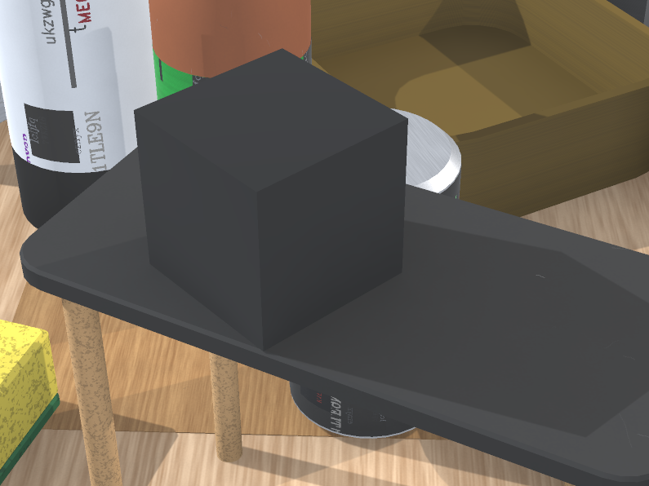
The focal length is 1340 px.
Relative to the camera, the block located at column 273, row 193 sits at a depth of 338 mm.
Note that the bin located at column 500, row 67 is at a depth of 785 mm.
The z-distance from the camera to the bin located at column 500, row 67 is 785 mm.
